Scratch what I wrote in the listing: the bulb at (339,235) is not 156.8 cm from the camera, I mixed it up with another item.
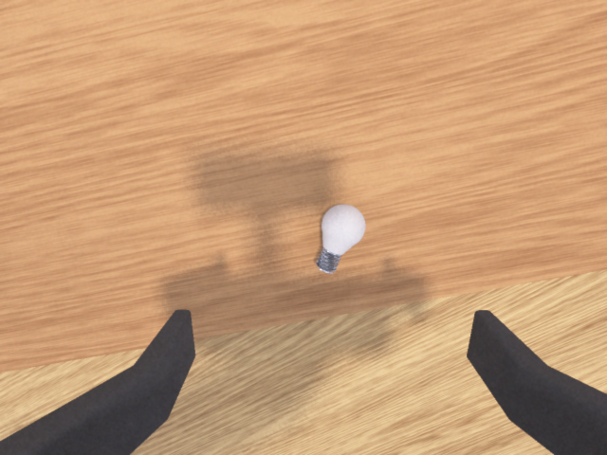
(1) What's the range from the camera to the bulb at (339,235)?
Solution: Roughly 19.9 cm
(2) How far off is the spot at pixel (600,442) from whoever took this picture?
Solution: Roughly 7.4 cm
